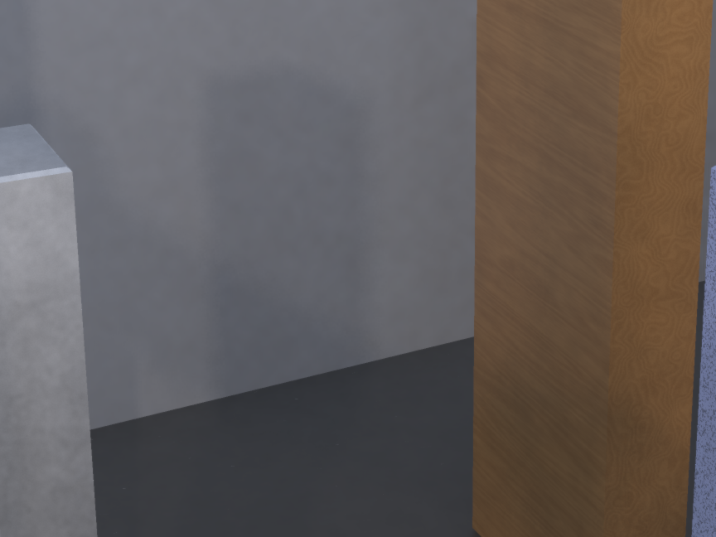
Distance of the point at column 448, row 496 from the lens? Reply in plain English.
The distance from the camera to the point at column 448, row 496 is 340 cm.
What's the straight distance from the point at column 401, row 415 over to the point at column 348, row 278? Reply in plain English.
The distance from the point at column 401, row 415 to the point at column 348, row 278 is 26 cm.
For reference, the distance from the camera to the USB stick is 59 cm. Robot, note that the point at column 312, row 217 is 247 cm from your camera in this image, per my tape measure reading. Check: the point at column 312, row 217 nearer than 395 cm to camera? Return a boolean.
True
